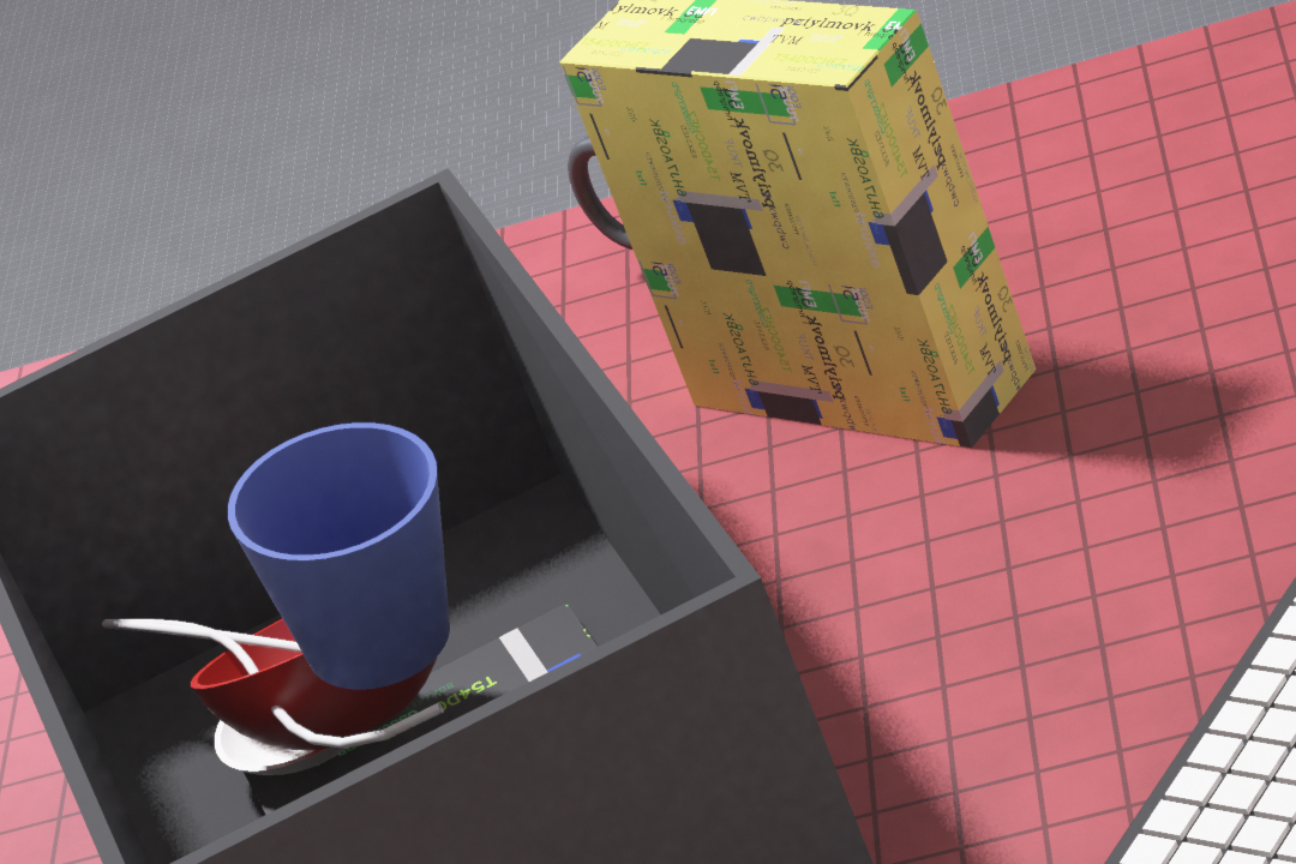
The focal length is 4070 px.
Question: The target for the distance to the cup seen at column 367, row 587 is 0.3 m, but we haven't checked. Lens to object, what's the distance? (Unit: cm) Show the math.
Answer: Actual size ≈ 7.5 cm
Edge pixels: (252, 565), (442, 549)
Size in the image = √((442 - 252)² + (565 - 549)²) = 191 px
Depth = focal length × actual size / size in the image = 4070 × 7.5 / 191 = 159.8 cm
